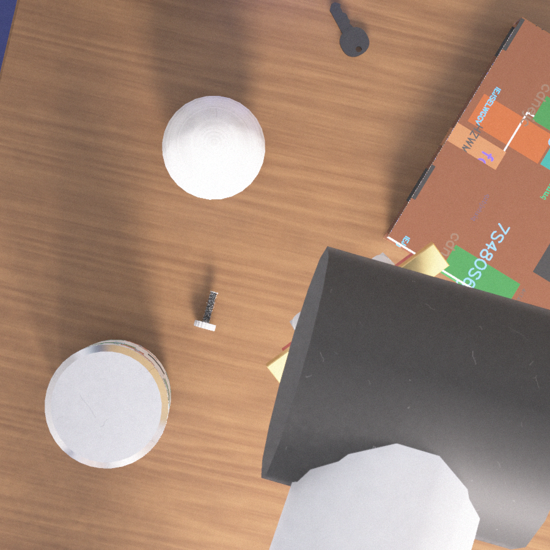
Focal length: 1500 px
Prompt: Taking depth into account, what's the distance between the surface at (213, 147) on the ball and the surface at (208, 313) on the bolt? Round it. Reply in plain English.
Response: Close to 0.12m.

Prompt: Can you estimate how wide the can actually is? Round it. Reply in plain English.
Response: 0.07m wide.

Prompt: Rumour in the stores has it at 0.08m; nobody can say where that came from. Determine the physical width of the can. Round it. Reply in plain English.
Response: Probably around 0.07m.

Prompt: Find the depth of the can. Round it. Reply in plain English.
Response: It's roughly 0.89m from the lens.

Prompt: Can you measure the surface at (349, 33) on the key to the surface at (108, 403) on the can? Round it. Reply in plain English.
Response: roughly 0.3m

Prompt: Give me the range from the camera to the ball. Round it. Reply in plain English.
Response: Estimated at 0.94m.

